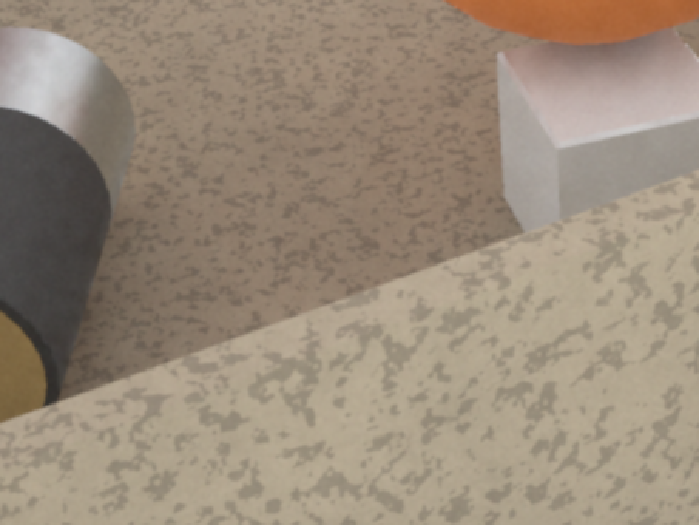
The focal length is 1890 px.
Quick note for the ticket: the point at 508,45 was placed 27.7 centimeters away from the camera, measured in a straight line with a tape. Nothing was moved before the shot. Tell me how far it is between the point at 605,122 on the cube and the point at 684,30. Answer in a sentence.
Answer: From the point at 605,122 on the cube to the point at 684,30 it is 6.5 centimeters.
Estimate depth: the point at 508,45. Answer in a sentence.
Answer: In camera coordinates, the point at 508,45 has a depth of 27.7 centimeters.
